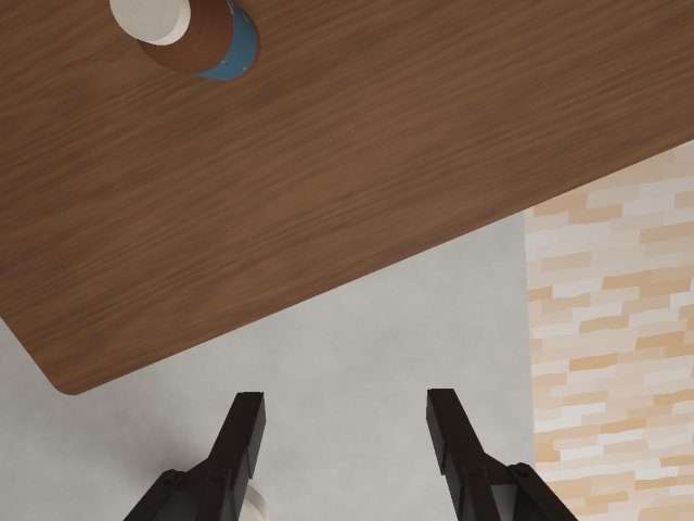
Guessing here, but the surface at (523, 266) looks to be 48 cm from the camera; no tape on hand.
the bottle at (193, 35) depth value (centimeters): 21
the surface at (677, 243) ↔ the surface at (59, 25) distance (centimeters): 140
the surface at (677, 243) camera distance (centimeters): 120
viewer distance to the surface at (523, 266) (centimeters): 36
